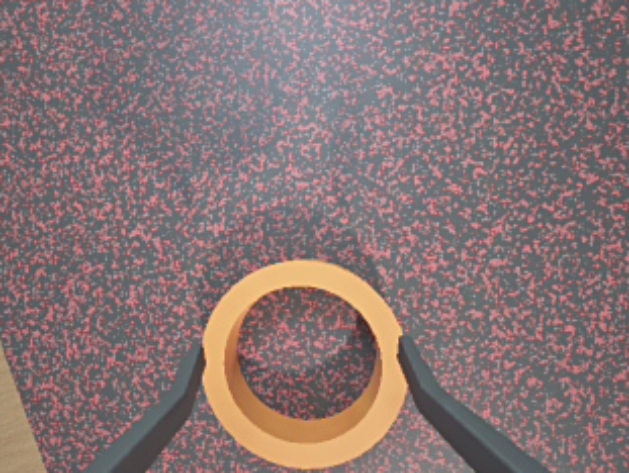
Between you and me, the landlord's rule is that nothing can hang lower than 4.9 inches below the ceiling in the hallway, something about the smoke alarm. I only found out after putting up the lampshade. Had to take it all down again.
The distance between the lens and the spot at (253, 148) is 7.8 inches.
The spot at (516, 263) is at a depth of 7.4 inches.
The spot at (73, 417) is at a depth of 7.7 inches.
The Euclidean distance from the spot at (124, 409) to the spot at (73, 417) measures 1.3 inches.
